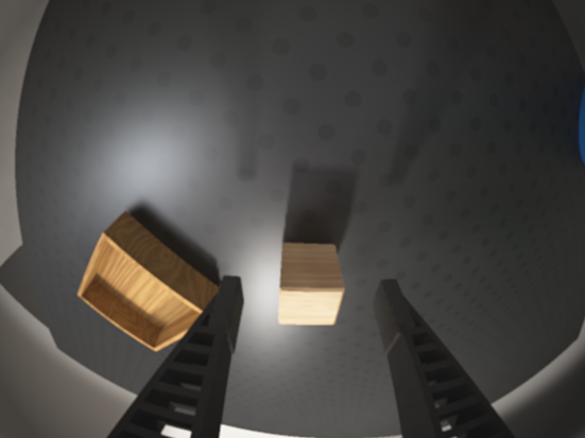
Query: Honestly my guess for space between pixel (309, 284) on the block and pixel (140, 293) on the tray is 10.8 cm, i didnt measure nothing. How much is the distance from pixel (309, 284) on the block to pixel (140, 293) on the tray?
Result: 14.1 cm
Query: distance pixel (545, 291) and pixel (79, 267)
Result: 51.6 cm
